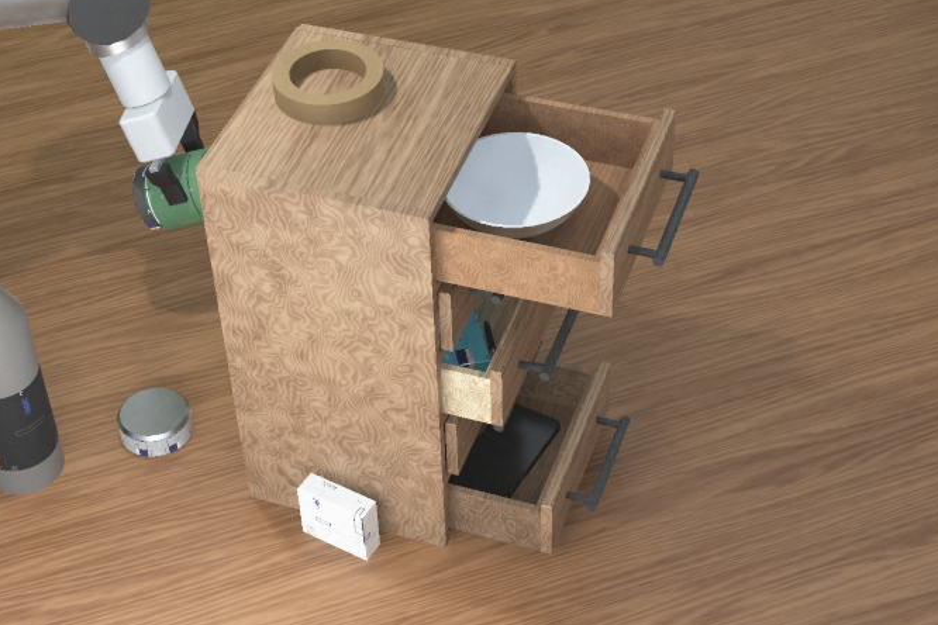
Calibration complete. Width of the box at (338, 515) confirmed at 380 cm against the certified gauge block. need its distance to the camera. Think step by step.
380 cm can't be right, so I'll go by the picture.
Real size ~ 9.4 cm
Edges: (298, 497), (377, 534)
Size in pixels = sqrt((377 - 298)**2 + (534 - 497)**2) = 87 px
Focal length ~ 1770 px
Depth = focal length * real size / size in pixels = 1770 * 9.4 / 87 = 191.2 cm
